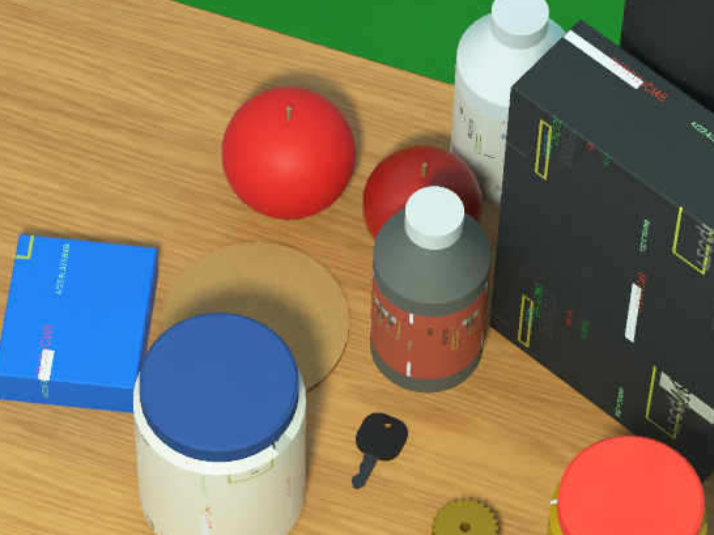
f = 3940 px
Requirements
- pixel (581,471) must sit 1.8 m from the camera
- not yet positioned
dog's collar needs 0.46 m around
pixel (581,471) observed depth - 1.92 m
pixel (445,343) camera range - 2.06 m
